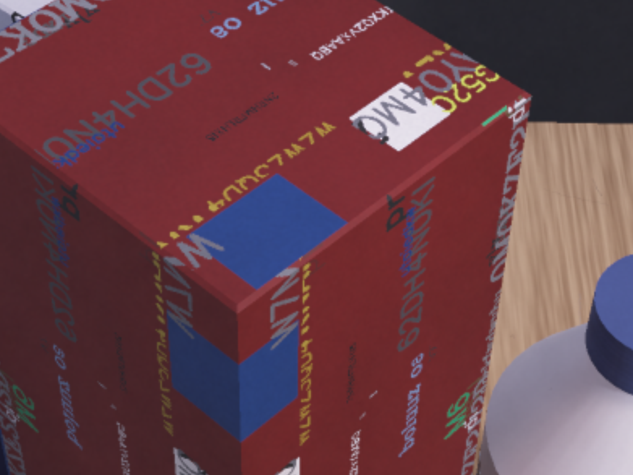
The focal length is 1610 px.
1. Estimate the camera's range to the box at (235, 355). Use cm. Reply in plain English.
About 24.2 centimeters from the camera.
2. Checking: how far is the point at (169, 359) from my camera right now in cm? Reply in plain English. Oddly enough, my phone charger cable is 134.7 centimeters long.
26 centimeters or so.
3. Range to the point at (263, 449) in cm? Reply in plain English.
Roughly 26.4 centimeters from the viewpoint.
